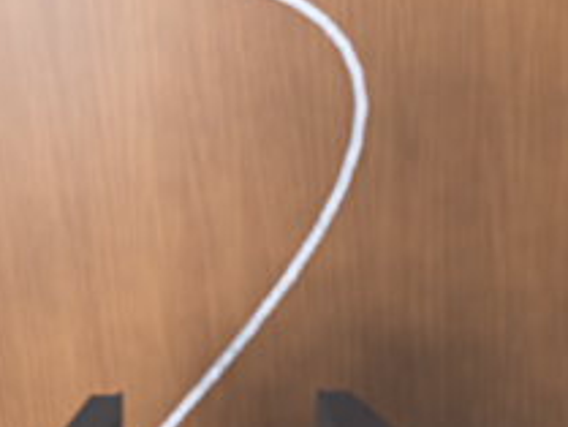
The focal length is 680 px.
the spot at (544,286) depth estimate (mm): 294
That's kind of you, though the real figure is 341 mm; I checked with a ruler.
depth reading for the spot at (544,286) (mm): 341
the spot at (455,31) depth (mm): 300
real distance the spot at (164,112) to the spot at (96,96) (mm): 30
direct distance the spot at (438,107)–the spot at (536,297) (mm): 101
